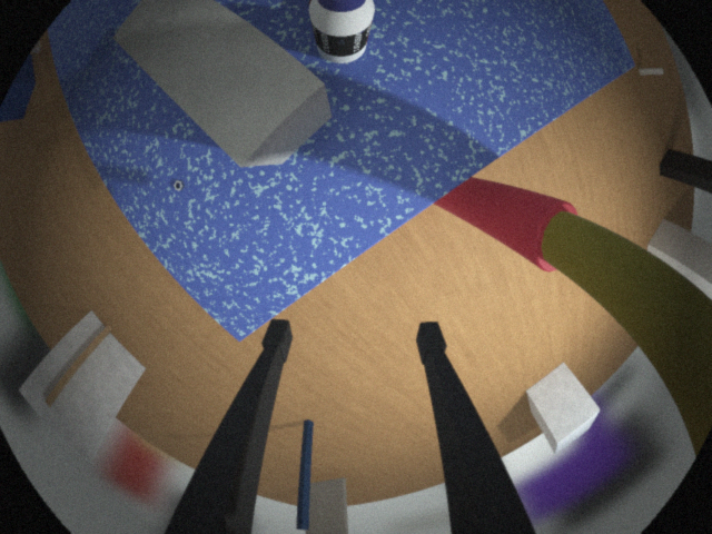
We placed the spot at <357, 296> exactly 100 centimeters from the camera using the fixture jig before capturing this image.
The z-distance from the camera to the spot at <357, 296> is 100 centimeters.
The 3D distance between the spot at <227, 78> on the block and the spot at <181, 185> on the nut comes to 14.2 centimeters.
